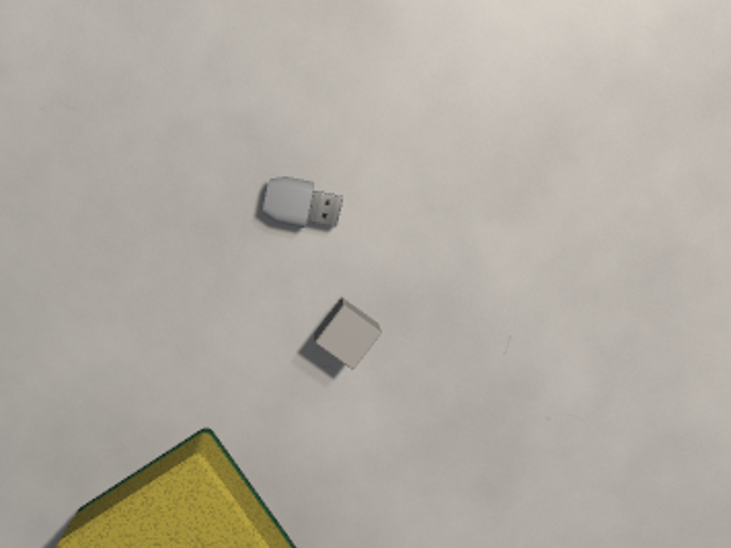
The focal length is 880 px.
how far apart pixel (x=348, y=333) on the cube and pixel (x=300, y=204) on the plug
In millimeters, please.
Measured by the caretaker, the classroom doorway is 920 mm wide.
53 mm
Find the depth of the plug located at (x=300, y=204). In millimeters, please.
341 mm
